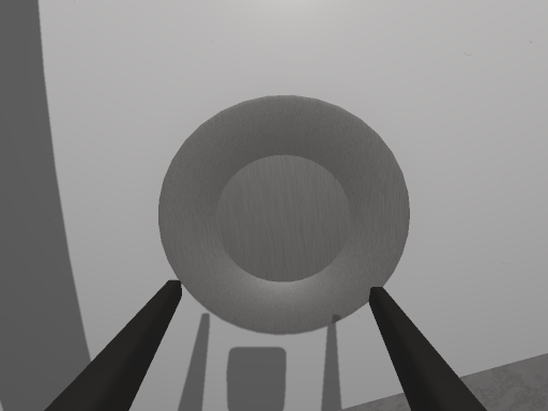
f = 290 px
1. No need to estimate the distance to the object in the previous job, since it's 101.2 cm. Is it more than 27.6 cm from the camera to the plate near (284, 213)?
no
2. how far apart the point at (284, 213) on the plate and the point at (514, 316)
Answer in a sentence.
Measured point to point, the point at (284, 213) on the plate and the point at (514, 316) are 21.9 cm apart.
